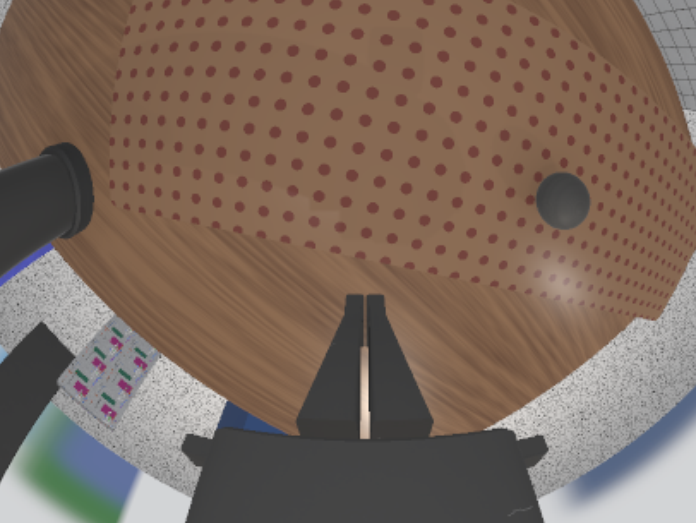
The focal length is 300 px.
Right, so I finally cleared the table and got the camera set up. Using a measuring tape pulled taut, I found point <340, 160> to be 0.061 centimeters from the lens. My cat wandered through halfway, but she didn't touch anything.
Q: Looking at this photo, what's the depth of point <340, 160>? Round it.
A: 0.061 centimeters can't be right. It looks like about 18 centimeters.
